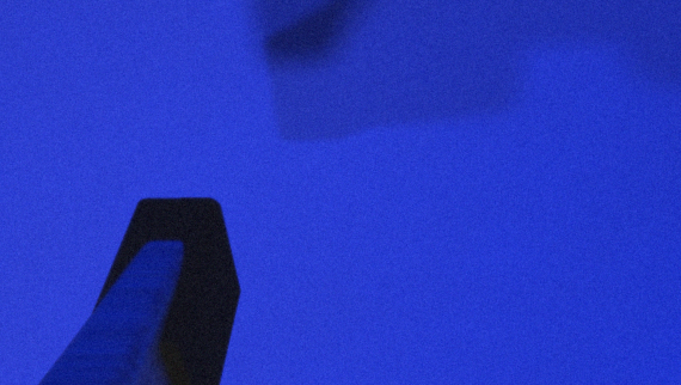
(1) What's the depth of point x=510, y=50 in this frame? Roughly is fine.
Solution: Depth: 11 cm.
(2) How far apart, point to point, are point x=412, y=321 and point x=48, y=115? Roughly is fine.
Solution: 8 cm
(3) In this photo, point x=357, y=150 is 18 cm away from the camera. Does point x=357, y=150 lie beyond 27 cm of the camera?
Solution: No
